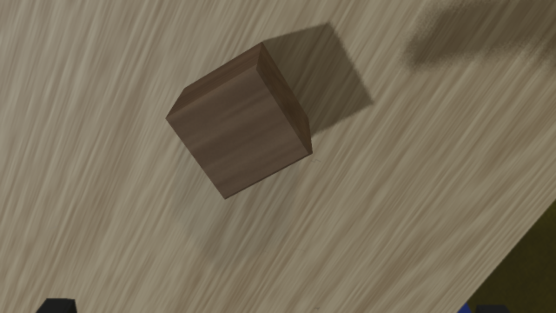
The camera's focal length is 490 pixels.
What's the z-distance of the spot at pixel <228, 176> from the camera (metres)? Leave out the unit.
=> 0.193
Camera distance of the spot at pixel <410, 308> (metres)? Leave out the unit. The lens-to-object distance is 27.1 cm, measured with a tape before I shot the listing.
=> 0.271
